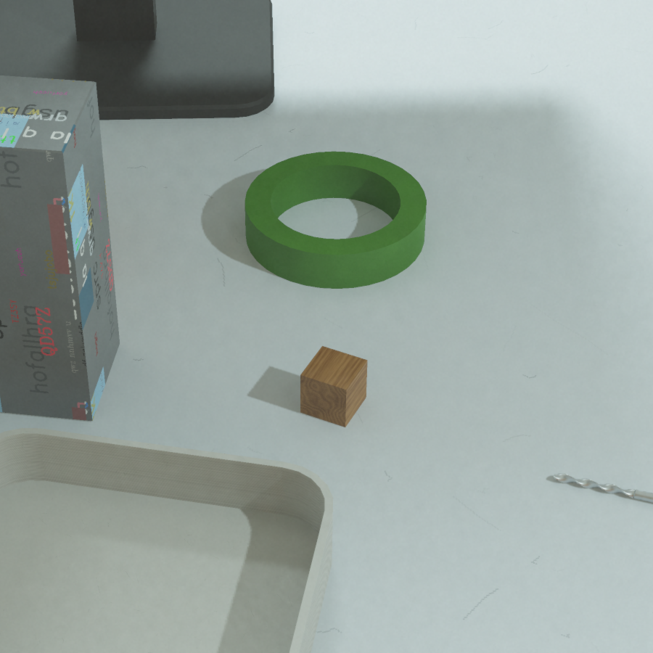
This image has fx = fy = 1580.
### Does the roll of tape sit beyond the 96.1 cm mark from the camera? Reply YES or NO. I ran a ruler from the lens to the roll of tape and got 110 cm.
YES

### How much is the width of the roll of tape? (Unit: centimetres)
12.9 cm

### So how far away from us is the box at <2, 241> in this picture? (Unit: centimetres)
93.3 cm

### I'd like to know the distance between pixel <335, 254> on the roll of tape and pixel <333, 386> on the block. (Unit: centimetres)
14.1 cm

